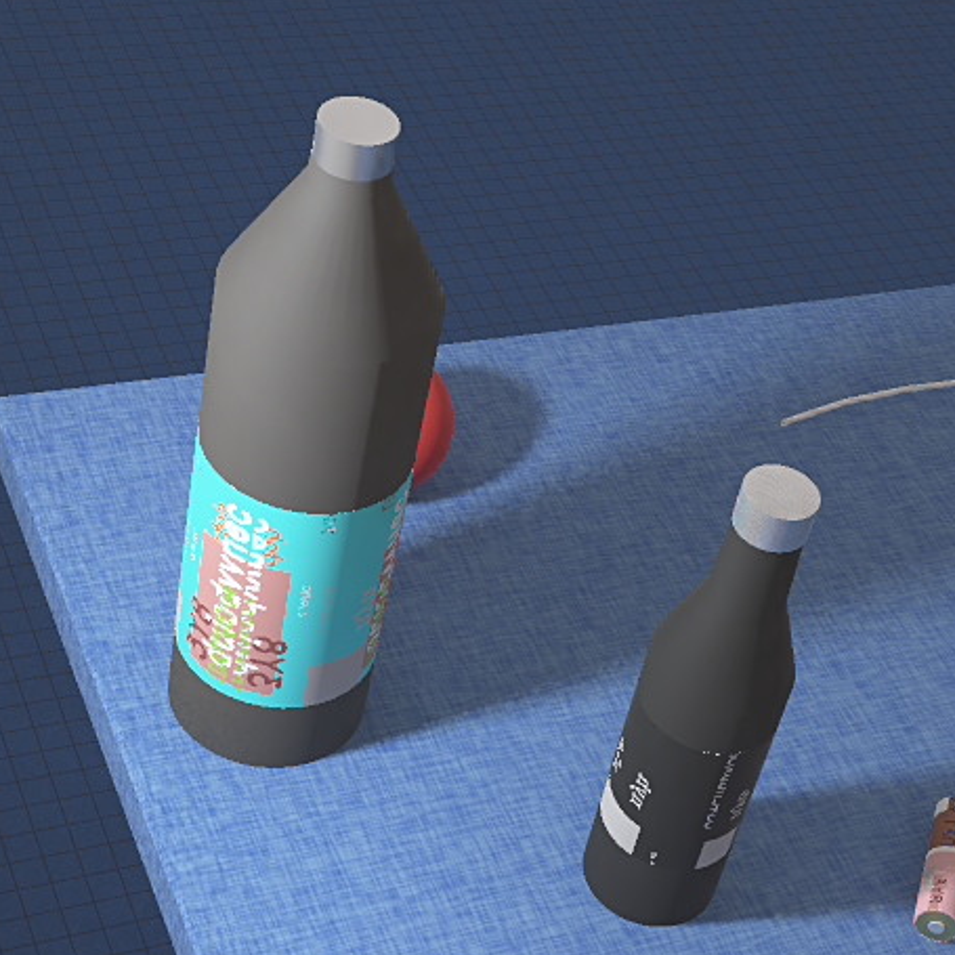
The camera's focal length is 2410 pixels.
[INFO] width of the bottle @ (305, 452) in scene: 8 cm.
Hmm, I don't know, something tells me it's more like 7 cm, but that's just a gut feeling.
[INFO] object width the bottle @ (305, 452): 8 cm.
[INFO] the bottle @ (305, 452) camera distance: 92 cm.
